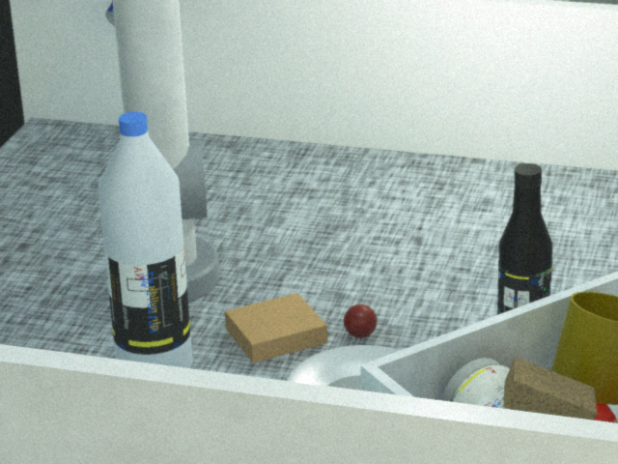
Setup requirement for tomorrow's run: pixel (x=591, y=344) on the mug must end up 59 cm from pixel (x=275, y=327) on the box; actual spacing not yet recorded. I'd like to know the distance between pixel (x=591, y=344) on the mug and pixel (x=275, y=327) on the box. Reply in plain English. Straight-line distance, pixel (x=591, y=344) on the mug to pixel (x=275, y=327) on the box: 41 cm.
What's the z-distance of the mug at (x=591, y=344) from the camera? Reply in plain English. The z-distance from the camera to the mug at (x=591, y=344) is 173 cm.
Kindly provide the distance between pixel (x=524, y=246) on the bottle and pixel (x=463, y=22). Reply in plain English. Pixel (x=524, y=246) on the bottle and pixel (x=463, y=22) are 54 cm apart.
